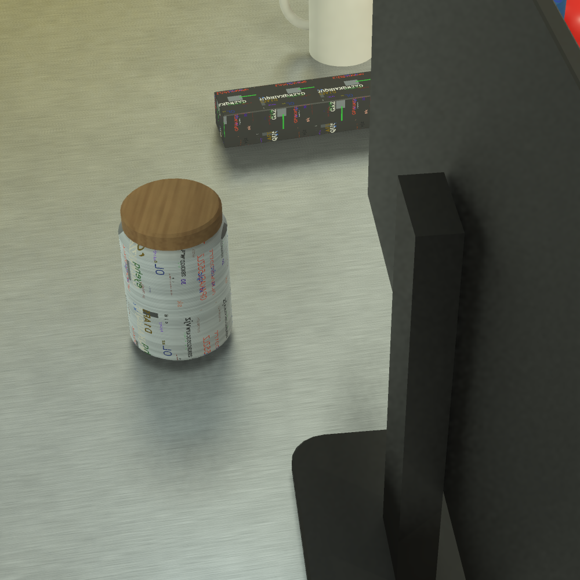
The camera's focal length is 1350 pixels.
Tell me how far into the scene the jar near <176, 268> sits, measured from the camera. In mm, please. approximately 961 mm
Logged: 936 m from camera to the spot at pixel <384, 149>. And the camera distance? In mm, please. Roughly 936 mm. The 936 m figure must have the wrong number or unit.
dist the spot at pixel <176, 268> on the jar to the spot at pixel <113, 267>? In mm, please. approximately 167 mm
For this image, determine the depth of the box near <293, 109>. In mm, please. approximately 1244 mm
